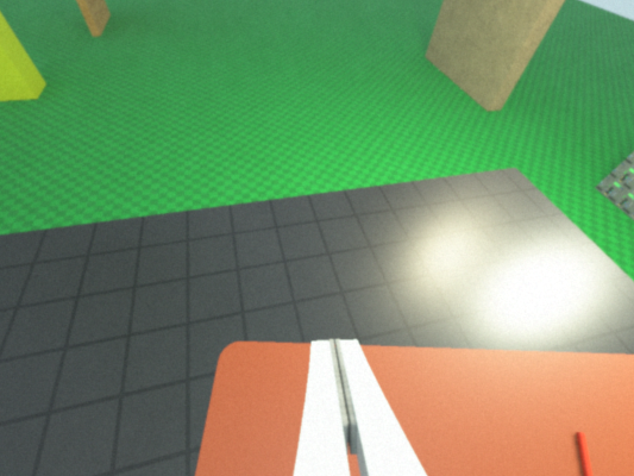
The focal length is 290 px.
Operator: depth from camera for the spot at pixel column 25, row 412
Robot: 19.3 cm.
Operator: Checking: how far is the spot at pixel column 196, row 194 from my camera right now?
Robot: 123 cm.
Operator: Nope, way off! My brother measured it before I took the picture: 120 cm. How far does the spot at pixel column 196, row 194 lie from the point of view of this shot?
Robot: 120 cm.
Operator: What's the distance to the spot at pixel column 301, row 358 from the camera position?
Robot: 22.4 cm.
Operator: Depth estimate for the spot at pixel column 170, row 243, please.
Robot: 28.5 cm.
